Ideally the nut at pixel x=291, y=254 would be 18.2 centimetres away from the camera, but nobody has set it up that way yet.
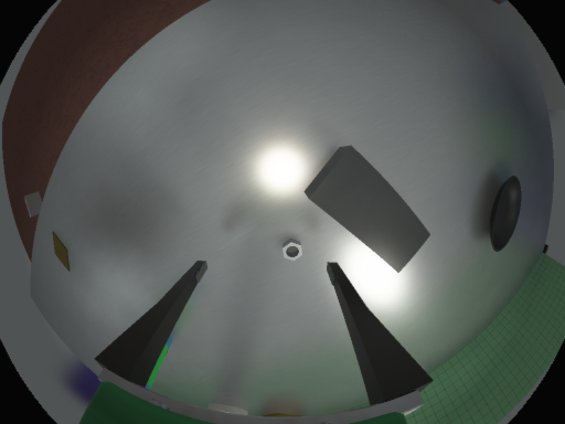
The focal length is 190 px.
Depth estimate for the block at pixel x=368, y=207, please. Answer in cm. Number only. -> 10.6
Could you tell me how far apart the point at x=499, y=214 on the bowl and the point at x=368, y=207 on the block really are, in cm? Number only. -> 22.2
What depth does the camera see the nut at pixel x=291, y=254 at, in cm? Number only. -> 13.5
